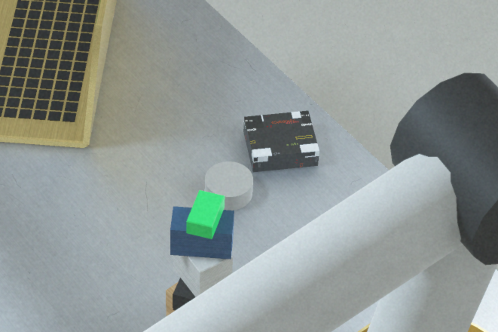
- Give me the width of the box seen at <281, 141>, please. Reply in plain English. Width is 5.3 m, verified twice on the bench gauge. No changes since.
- It looks closer to 0.09 m, so I'd double-check that 5.3 m.
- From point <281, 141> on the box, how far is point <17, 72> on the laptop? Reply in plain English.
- I'd say 0.37 m.
